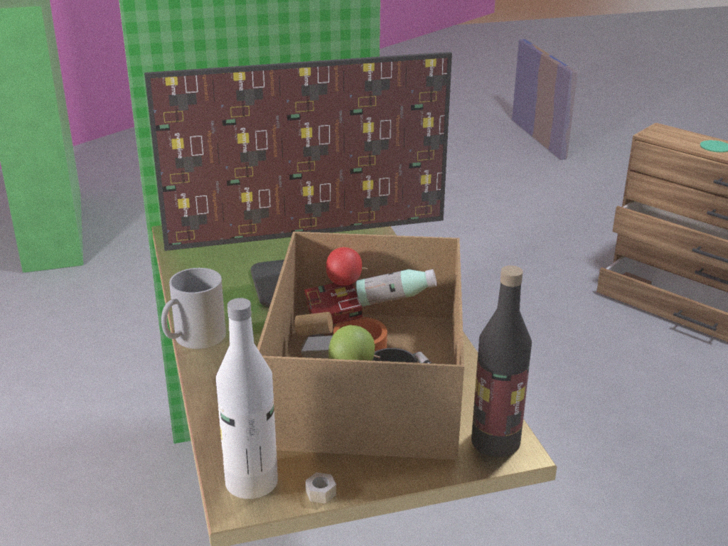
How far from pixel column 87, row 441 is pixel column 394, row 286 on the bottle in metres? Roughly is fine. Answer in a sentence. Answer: A straight line from pixel column 394, row 286 on the bottle to pixel column 87, row 441 would be 1.2 m long.
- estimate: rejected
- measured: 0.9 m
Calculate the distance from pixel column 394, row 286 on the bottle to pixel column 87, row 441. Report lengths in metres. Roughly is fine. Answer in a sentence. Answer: The distance from pixel column 394, row 286 on the bottle to pixel column 87, row 441 is 0.9 m.
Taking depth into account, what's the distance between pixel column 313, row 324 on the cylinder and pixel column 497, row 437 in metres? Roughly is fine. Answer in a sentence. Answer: A straight line from pixel column 313, row 324 on the cylinder to pixel column 497, row 437 would be 0.3 m long.
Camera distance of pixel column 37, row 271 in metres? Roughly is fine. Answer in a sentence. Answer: Measured from the camera, pixel column 37, row 271 is 2.4 m away.
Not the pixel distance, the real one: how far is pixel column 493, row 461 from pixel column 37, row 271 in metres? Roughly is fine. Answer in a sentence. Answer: The straight-line distance between pixel column 493, row 461 and pixel column 37, row 271 is 1.7 m.
